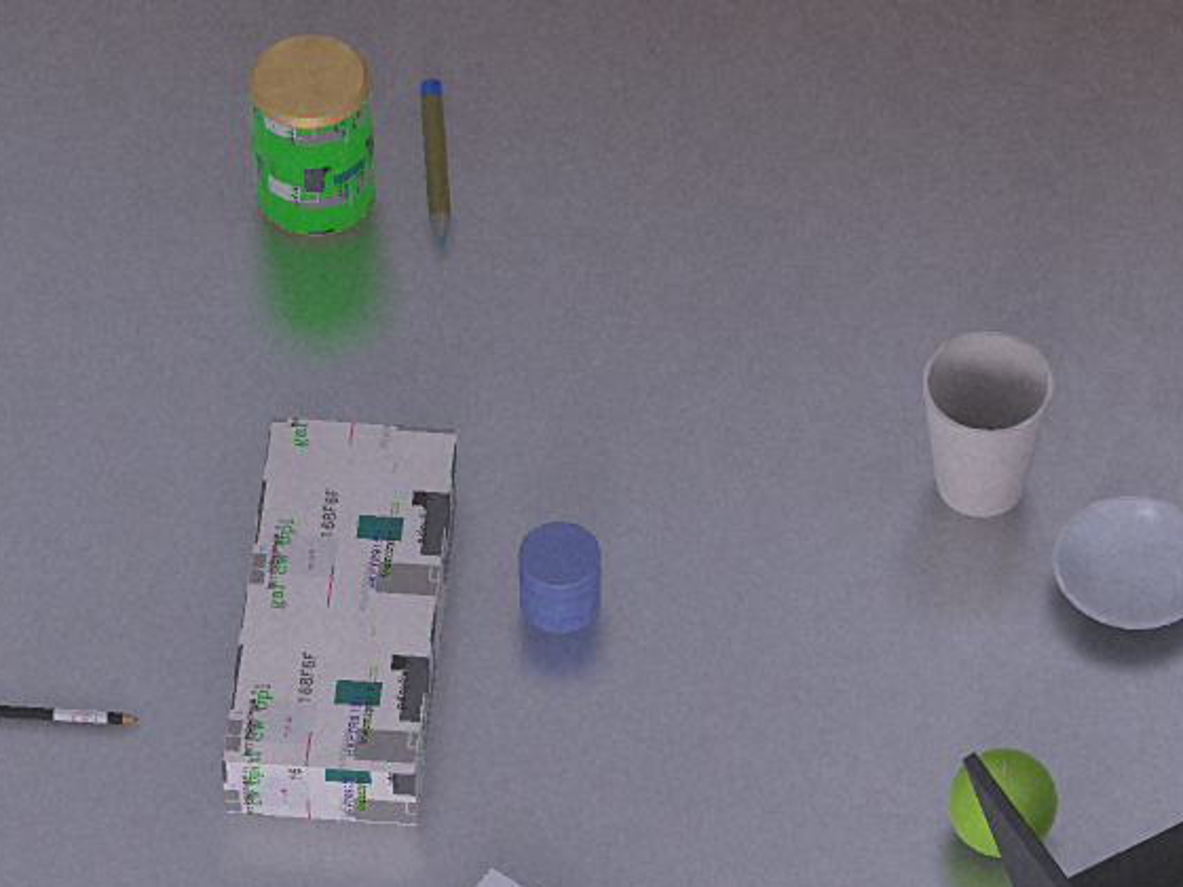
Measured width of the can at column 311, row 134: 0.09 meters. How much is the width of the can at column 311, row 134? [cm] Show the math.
Actual size ≈ 9.0 cm (given)
There's nothing to calculate: the width is 9.0 cm.
